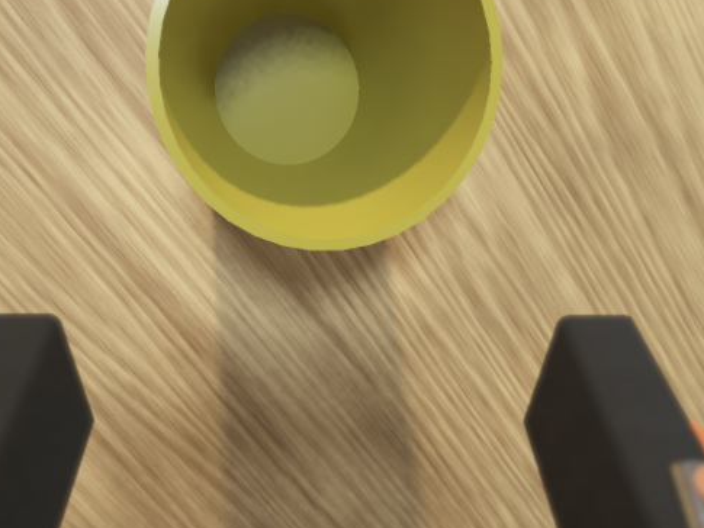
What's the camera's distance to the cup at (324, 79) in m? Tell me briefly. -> Estimated at 0.251 m.
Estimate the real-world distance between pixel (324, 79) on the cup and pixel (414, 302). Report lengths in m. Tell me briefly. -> They're about 0.102 m apart.
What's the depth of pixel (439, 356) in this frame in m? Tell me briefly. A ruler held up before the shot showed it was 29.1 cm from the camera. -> 0.291 m.
